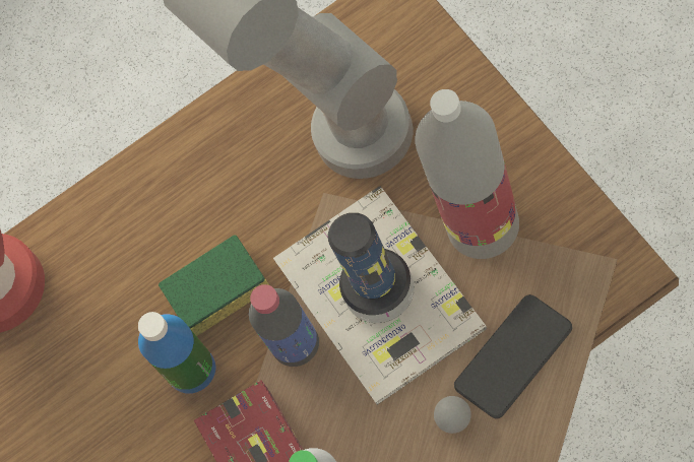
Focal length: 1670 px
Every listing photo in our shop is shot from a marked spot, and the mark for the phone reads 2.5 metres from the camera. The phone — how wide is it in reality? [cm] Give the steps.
Depth = 250.0 cm (given)
Opposite edges: (490, 338), (535, 374)
Size in the image = √((535 - 490)² + (374 - 338)²) = 58 px
True size = depth × size in the image / focal length = 250.0 × 58 / 1670 = 8.7 cm
